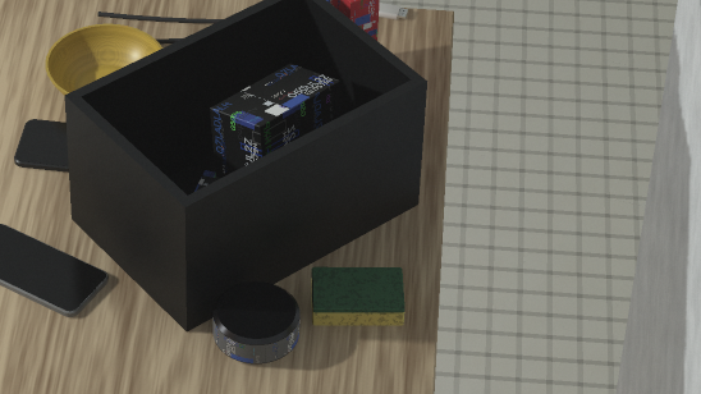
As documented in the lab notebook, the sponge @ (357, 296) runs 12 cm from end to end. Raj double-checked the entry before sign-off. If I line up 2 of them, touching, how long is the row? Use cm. 24
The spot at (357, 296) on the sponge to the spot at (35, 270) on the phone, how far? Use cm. 44
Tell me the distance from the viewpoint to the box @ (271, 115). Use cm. 320
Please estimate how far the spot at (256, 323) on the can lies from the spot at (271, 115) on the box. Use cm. 27
